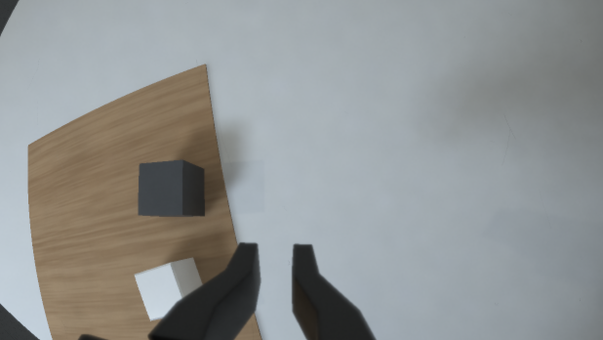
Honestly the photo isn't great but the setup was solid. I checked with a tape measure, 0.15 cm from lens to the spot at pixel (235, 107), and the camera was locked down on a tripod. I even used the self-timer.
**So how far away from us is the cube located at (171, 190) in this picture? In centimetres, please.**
19.6 cm

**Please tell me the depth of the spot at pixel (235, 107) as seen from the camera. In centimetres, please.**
It looks closer to 24.4 cm, so I'd double-check that 0.15 cm.

